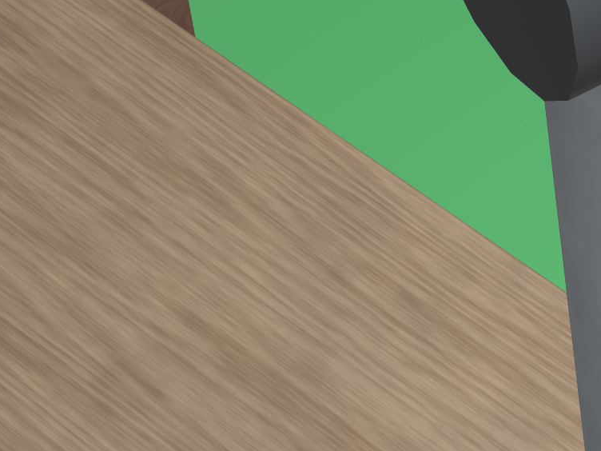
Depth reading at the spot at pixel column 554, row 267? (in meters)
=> Close to 2.7 metres.
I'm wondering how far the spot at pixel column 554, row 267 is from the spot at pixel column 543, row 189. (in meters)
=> Roughly 0.1 metres in a straight line.
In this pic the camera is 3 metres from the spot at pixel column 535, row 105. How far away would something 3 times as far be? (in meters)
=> Going by the figure you gave, it's 9 metres.
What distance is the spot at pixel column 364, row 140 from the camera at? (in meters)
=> The camera is 3 metres from the spot at pixel column 364, row 140.
